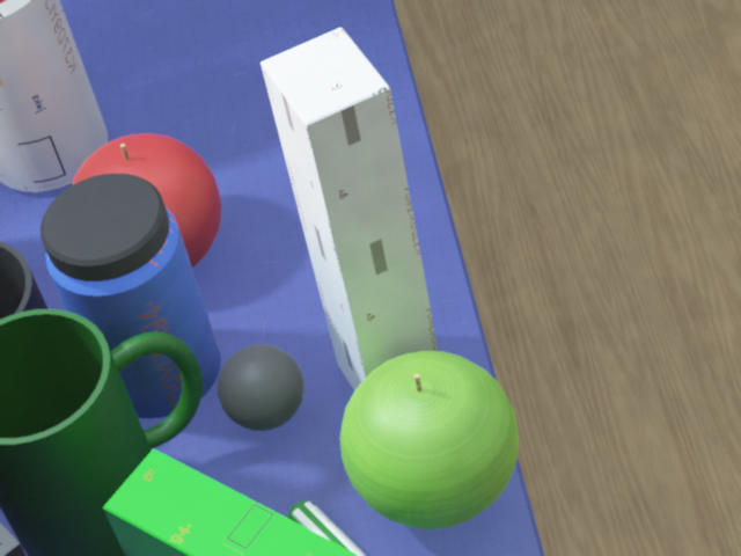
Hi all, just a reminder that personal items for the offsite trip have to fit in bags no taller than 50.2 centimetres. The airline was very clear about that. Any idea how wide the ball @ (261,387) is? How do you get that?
Depth ≈ 81.3 cm
Opposite edges: (218, 387), (303, 387)
Size in pixels = 303 - 218 = 85 px
Focal length ≈ 1660 px
Physical size = depth × size in pixels / focal length = 81.3 × 85 / 1660 = 4.2 cm
